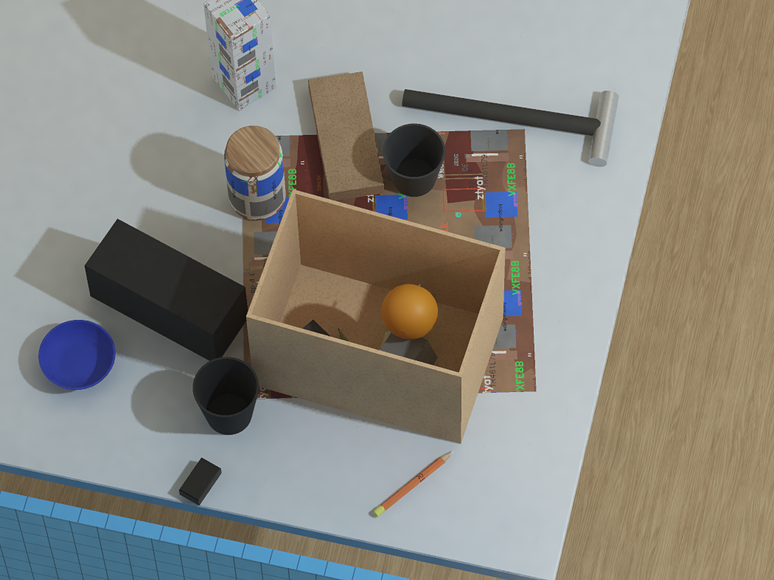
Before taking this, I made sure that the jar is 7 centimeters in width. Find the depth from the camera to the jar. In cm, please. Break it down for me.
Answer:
Real size ≈ 7.0 cm (from the question)
Opposite edges: (226, 176), (283, 169)
Apparent size = sqrt((283 - 226)^2 + (176 - 169)^2) = 57 px
Focal length ≈ 3780 px
Distance from the camera = focal length * real size / apparent size = 3780 * 7.0 / 57 = 464.2 cm
